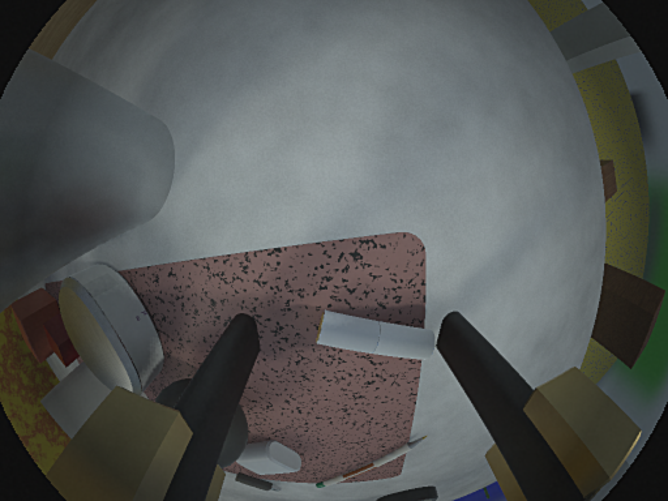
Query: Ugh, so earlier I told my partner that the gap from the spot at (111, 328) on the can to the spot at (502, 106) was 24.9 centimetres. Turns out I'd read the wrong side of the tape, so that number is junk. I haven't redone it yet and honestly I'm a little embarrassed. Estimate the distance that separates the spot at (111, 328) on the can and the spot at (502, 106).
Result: about 21.5 centimetres
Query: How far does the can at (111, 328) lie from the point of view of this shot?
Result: about 6.7 centimetres
